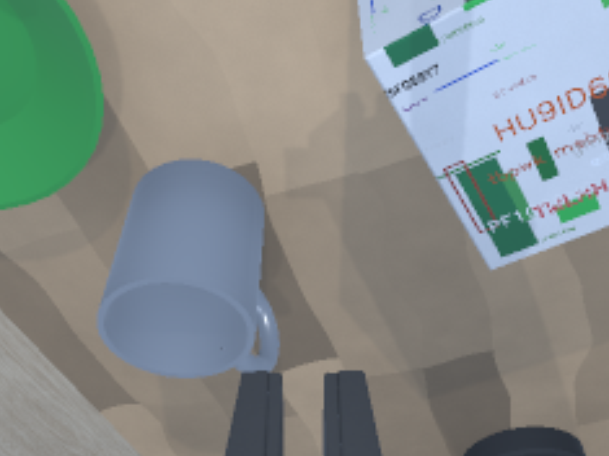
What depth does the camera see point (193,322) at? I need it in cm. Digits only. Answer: 32.6
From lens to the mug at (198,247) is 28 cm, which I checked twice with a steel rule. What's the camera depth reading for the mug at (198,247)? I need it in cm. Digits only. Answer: 28
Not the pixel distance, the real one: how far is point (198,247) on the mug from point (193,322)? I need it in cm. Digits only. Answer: 6.4
